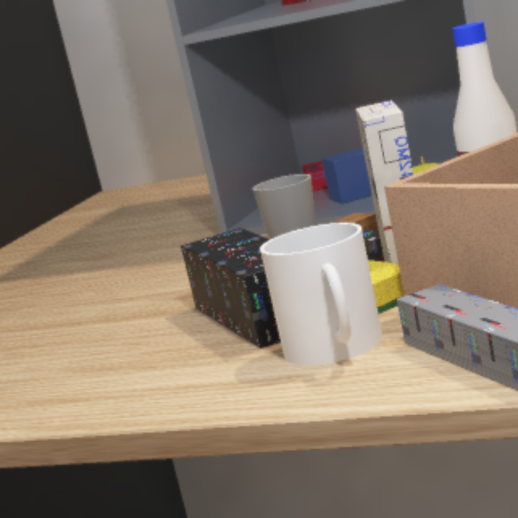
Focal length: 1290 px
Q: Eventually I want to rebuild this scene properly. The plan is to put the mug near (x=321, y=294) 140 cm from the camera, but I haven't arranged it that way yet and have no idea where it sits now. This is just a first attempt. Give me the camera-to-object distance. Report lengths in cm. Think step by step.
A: Real size ≈ 8.8 cm
Endpoints: (272, 305), (372, 283)
Apparent size = √((372 − 272)² + (305 − 283)²) = 102 px
Distance = focal length × real size ÷ apparent size = 1290 × 8.8 ÷ 102 = 111.3 cm
